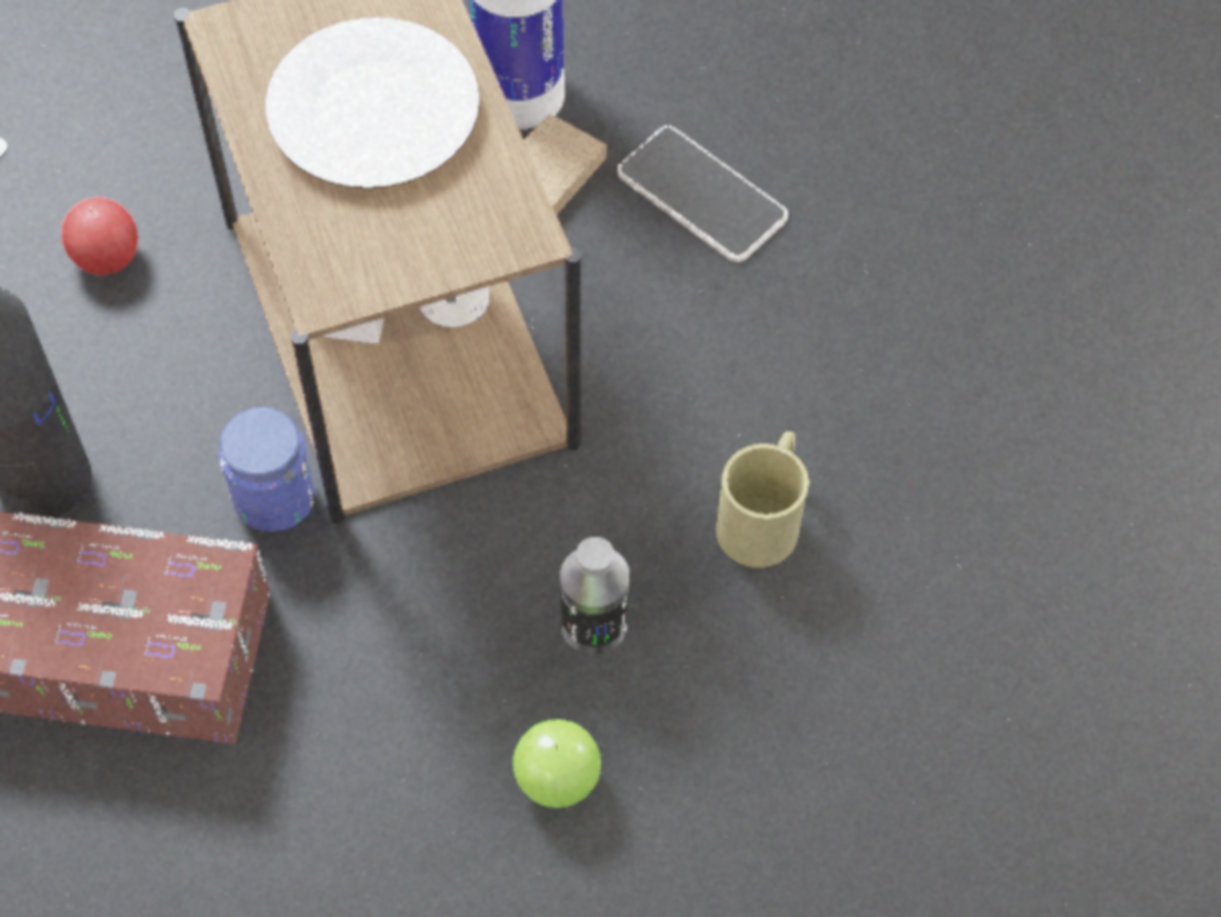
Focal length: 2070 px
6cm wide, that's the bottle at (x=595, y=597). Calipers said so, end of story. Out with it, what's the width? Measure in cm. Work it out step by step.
Actual size ≈ 6.0 cm (from the question)
There's nothing to calculate: the width is 6.0 cm.
